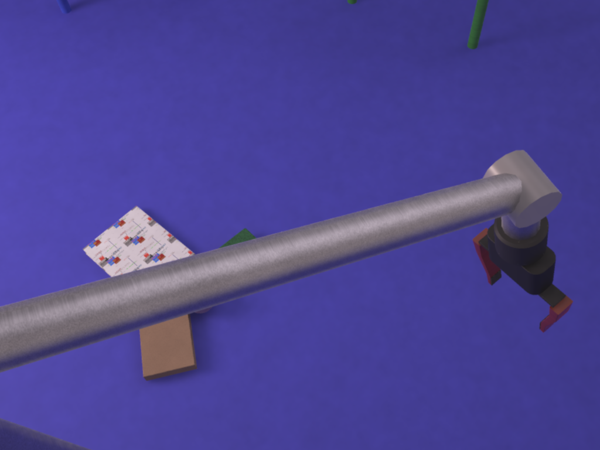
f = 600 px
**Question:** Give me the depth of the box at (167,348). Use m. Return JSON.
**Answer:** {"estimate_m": 1.178}

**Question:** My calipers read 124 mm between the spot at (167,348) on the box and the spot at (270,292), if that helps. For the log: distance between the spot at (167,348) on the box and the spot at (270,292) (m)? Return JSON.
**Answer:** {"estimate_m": 0.124}

